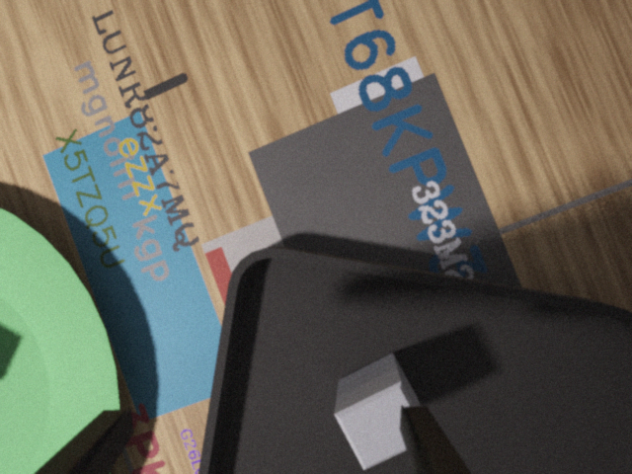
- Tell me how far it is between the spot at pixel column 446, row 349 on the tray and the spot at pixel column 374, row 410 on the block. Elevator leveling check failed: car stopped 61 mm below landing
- approximately 51 mm
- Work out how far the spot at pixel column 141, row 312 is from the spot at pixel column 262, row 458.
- approximately 91 mm
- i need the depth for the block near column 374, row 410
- approximately 137 mm
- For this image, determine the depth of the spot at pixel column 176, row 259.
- approximately 186 mm
